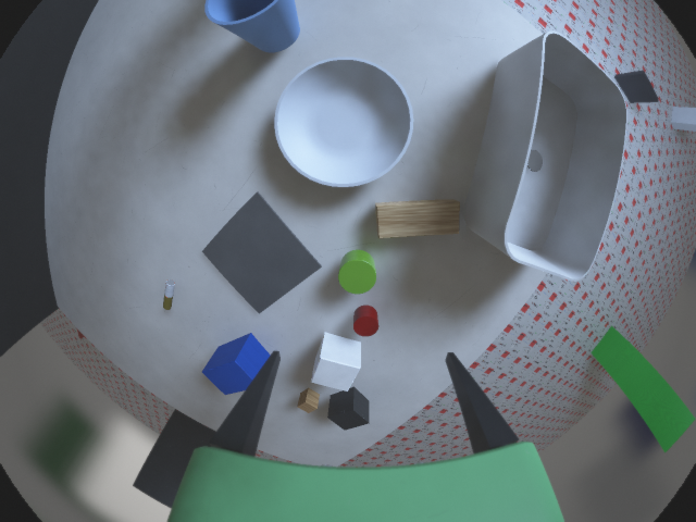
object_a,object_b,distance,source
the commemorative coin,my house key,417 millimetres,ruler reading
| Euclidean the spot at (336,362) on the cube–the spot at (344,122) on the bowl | 258 millimetres. |
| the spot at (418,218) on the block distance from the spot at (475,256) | 95 millimetres. |
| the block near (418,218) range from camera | 236 millimetres. |
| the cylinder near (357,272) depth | 249 millimetres. |
